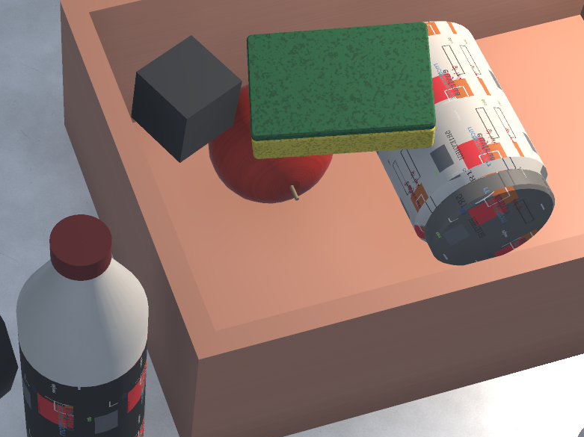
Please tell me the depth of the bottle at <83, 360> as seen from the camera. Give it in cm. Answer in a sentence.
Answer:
I'd say 82.9 cm.
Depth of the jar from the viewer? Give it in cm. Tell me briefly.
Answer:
About 97.2 cm from the camera.
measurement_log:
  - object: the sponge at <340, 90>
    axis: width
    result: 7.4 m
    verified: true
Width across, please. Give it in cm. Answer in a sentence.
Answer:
Roughly 7.4 cm. The 7.4 m figure must have the wrong number or unit.
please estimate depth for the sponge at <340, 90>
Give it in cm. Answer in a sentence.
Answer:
Its depth is about 96.4 cm.
